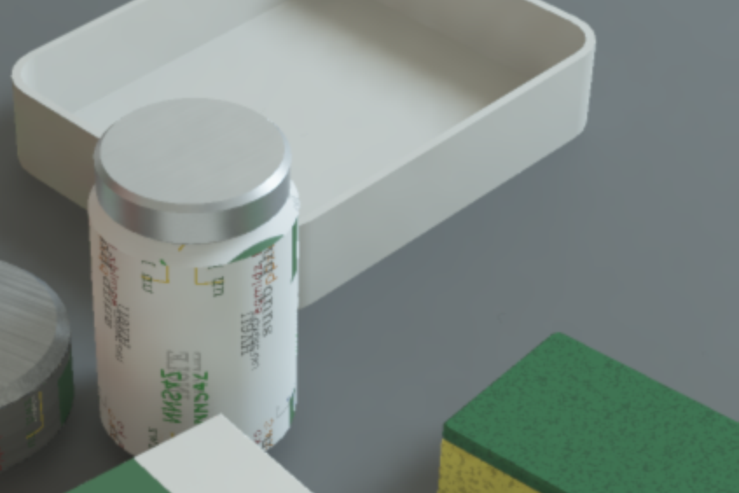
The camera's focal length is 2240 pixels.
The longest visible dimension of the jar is 10.1 cm.
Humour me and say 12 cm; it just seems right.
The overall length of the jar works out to 10.1 cm.
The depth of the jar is 66.6 cm.
